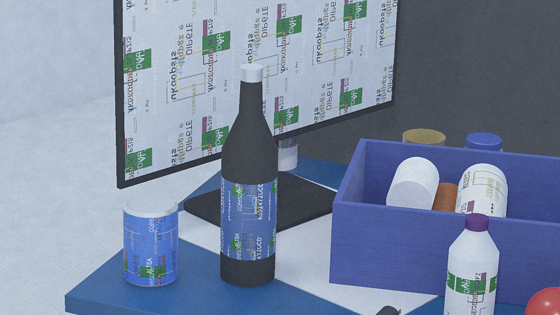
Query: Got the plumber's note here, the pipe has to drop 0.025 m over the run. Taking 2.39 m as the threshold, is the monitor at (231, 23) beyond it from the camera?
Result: No.
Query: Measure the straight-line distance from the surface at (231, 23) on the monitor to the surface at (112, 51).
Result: About 3.05 m apart.
